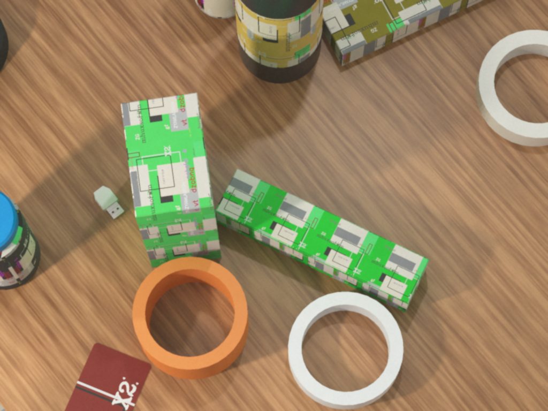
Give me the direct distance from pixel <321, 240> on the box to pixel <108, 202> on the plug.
0.2 meters
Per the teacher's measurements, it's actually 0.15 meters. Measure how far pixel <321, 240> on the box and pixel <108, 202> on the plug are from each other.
0.15 meters
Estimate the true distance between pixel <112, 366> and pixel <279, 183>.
0.17 meters
